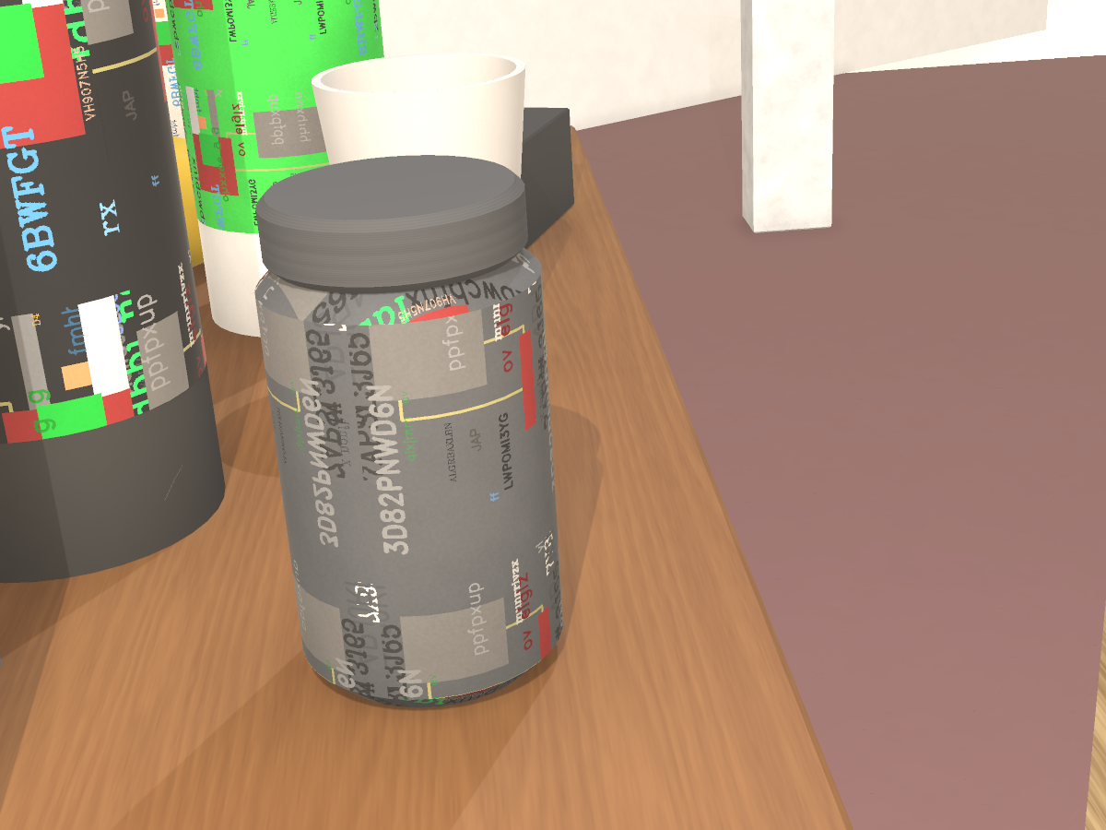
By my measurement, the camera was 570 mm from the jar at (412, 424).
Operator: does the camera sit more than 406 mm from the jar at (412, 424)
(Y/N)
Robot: Y
